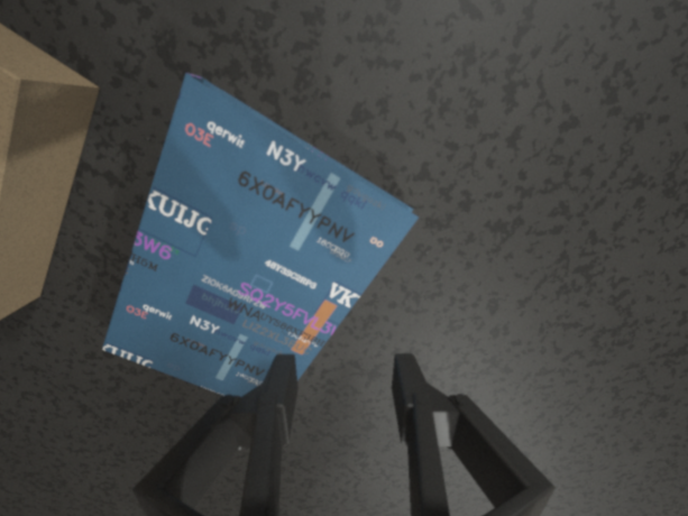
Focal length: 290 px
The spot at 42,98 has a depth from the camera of 11.2 centimeters.
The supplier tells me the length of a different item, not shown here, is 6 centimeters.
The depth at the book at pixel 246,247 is 15.2 centimeters.
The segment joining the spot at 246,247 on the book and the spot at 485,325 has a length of 15.7 centimeters.
